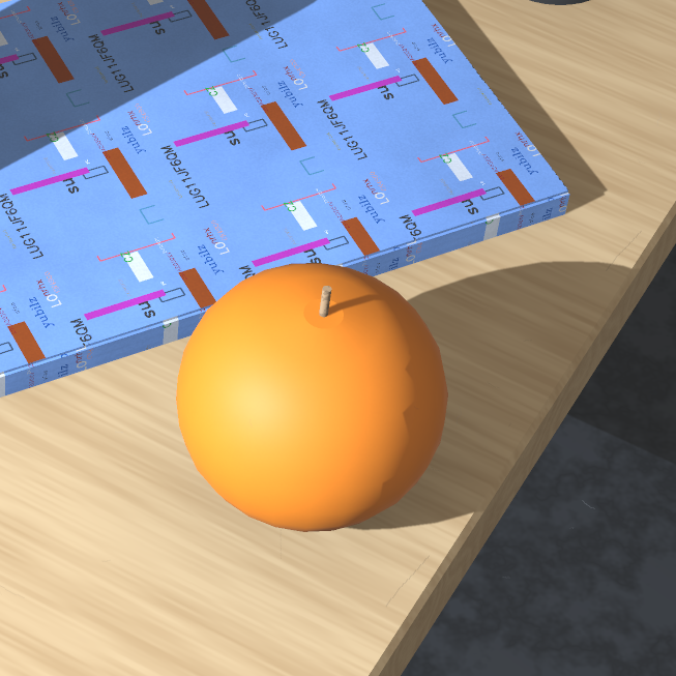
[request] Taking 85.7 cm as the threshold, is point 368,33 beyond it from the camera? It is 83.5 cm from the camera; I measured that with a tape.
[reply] no
